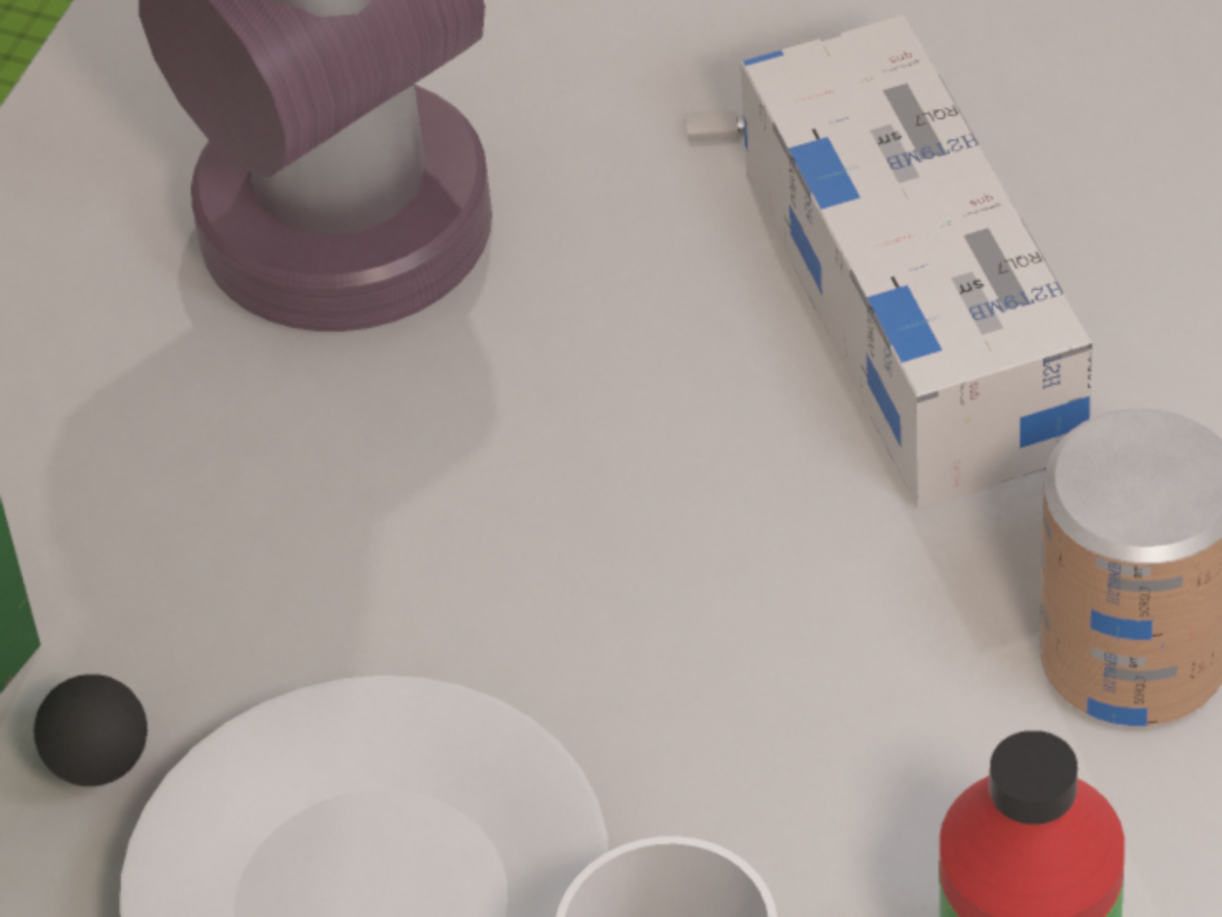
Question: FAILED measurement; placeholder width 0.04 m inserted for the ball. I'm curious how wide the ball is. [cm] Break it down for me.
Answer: Distance ≈ 155.9 cm
Endpoints: (40, 705), (140, 754)
Apparent span = √((140 - 40)² + (754 - 705)²) = 111 px
Focal length ≈ 4130 px
Physical span = distance × apparent span / focal length = 155.9 × 111 / 4130 = 4.2 cm
